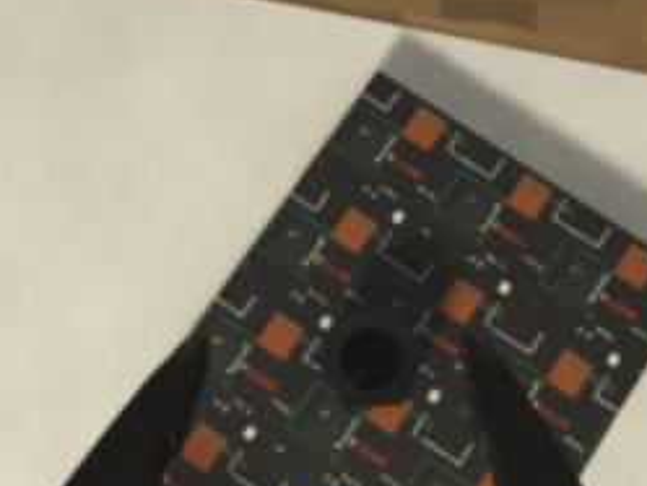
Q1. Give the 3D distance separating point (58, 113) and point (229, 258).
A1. Straight line: 4.1 in.

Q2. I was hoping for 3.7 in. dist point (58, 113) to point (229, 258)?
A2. Straight line: 4.1 in.

